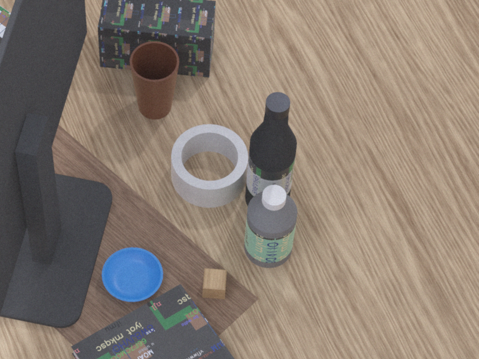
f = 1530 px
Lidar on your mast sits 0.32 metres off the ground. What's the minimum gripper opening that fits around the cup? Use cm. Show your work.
Depth ≈ 204.9 cm
Edge pixels: (133, 80), (175, 80)
Size in the image = 175 - 133 = 42 px
Actual size = depth · size in the image / focal length = 204.9 · 42 / 1530 = 5.6 cm
